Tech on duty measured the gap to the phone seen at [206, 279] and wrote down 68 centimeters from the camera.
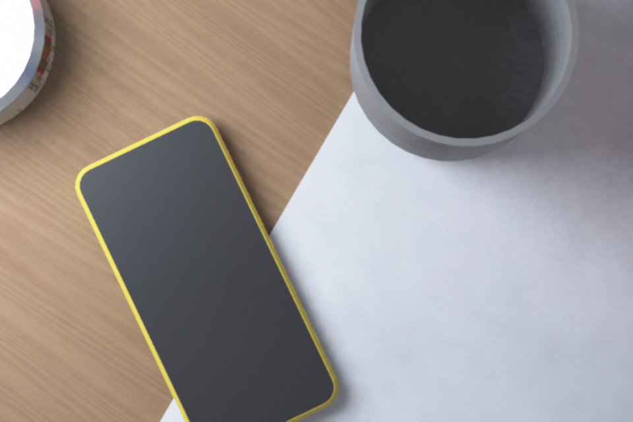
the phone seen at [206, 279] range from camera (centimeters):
68
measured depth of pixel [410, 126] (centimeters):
61
